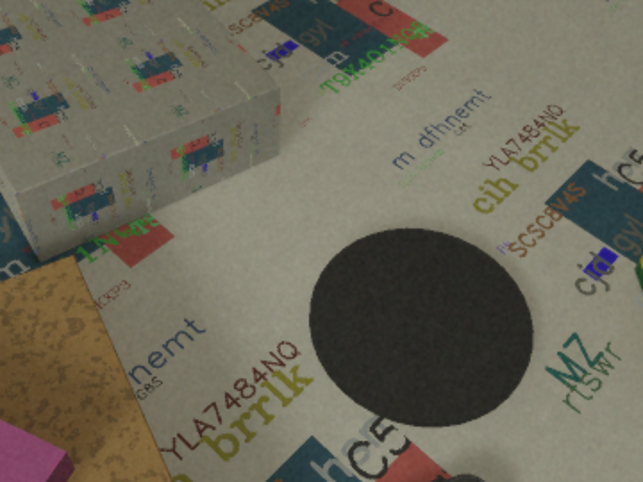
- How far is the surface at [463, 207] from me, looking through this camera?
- Approx. 39.6 centimetres.
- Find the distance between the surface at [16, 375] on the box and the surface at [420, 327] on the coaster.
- Approx. 16.6 centimetres.
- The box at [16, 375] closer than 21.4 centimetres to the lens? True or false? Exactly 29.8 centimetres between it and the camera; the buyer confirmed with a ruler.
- False.
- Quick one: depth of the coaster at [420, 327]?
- Approx. 34.8 centimetres.
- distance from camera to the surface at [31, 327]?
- Approx. 31 centimetres.
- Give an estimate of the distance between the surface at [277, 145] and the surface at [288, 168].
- Approx. 1.3 centimetres.
